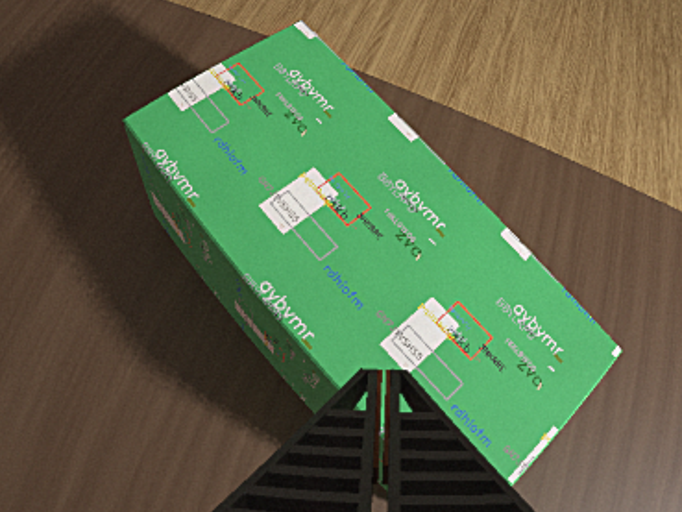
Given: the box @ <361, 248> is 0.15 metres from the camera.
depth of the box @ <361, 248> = 0.15 metres
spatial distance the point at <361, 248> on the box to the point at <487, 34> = 1.35 metres
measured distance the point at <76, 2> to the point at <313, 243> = 0.2 metres
